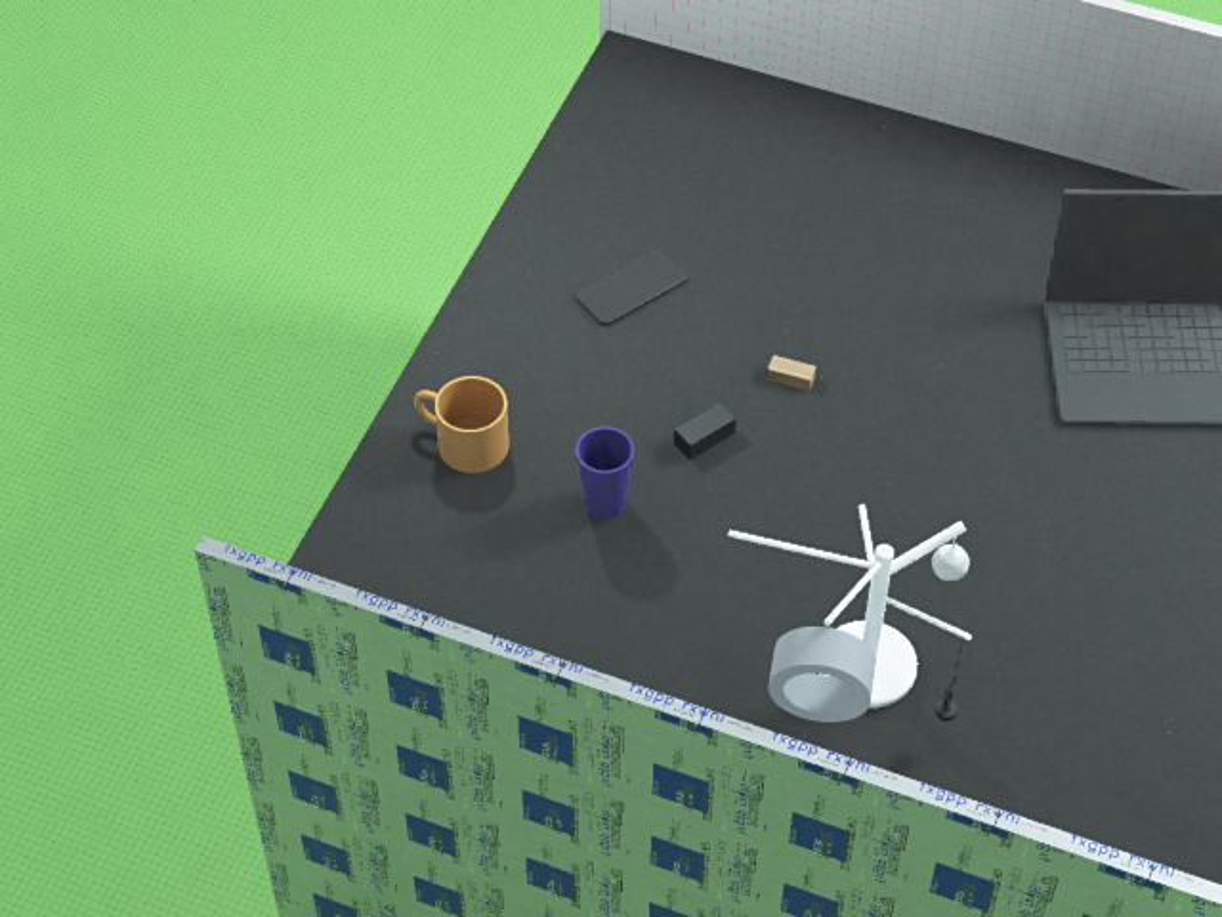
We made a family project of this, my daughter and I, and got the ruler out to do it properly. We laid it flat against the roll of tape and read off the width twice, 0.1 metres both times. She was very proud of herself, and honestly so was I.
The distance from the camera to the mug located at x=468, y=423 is 2.9 metres.
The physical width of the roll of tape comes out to 0.1 metres.
